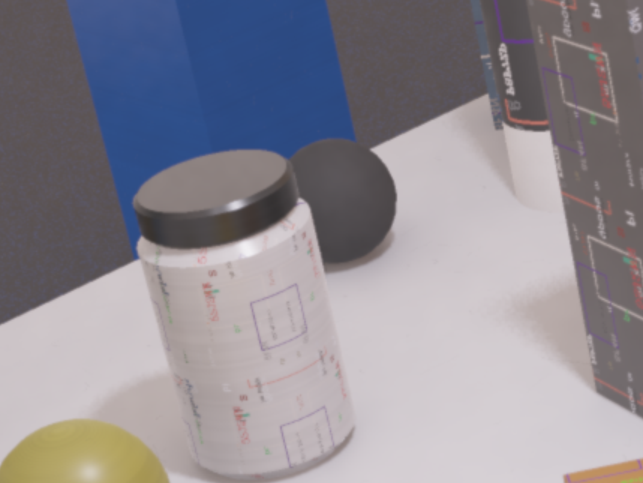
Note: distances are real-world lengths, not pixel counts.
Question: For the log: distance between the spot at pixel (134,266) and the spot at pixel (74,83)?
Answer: about 3.253 metres

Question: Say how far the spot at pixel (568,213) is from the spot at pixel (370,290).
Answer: about 0.184 metres

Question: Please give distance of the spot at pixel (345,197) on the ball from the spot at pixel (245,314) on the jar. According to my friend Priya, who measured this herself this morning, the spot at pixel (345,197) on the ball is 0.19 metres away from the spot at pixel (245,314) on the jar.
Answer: 0.19 metres

